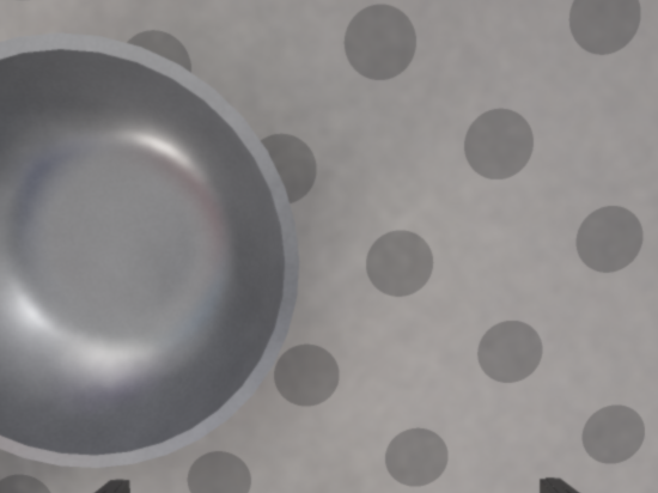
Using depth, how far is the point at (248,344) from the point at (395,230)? approximately 0.049 metres
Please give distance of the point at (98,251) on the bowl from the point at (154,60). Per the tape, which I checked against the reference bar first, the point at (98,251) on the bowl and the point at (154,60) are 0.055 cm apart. Roughly 0.055 metres. The 0.055 cm figure must have the wrong number or unit.
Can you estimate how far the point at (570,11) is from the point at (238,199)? approximately 0.095 metres
